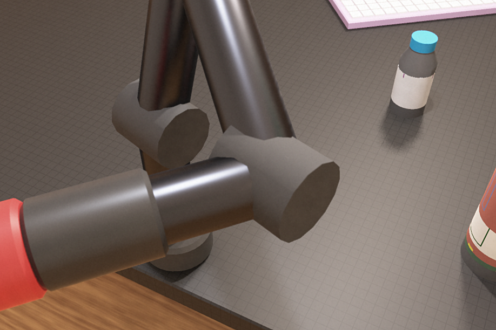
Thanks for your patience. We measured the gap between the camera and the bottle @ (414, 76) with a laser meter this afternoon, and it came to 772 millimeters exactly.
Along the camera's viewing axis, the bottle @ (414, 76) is 772 millimeters out.
